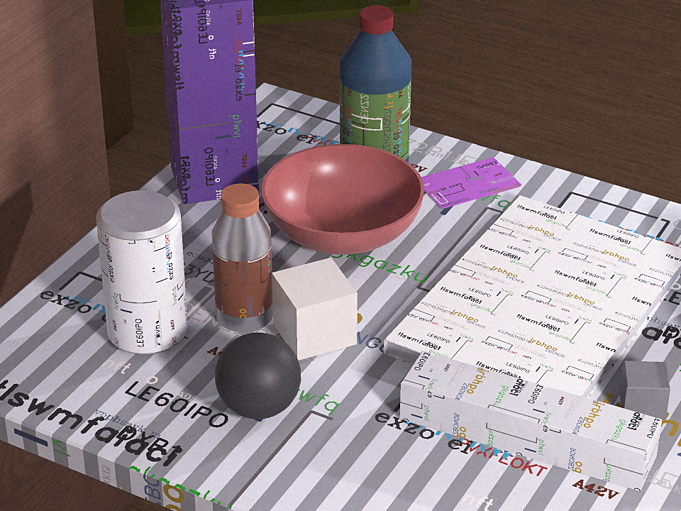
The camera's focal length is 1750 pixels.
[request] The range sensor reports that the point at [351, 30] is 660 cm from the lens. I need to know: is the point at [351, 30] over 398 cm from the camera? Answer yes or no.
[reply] yes
